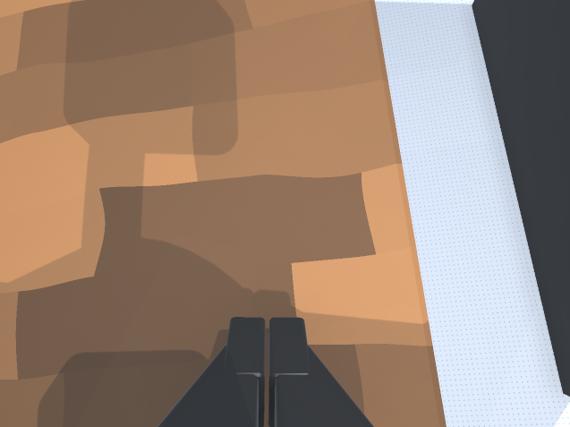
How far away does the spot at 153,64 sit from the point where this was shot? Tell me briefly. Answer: Roughly 14 cm.
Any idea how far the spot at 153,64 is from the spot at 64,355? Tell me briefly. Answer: ~10.3 cm
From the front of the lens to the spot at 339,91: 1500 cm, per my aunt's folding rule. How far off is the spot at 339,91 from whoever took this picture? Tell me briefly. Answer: About 12.8 cm, going by the photo. Is 1500 cm a typo?
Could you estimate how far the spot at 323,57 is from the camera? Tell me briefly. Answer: That's 13.1 cm.
